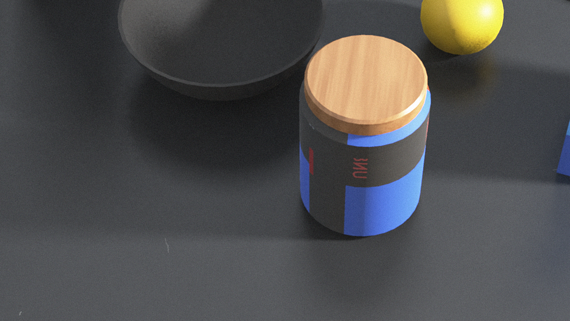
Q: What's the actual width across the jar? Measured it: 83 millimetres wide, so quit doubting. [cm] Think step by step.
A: True span ≈ 8.3 cm (as stated)
So the width is 8.3 cm.
